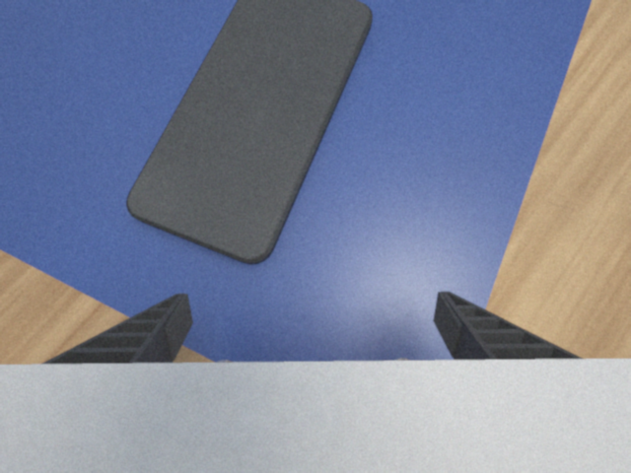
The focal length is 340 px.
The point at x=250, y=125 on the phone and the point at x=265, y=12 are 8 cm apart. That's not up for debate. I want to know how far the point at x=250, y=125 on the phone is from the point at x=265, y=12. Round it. 8 cm
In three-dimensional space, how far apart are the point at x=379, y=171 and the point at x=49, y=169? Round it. 19 cm
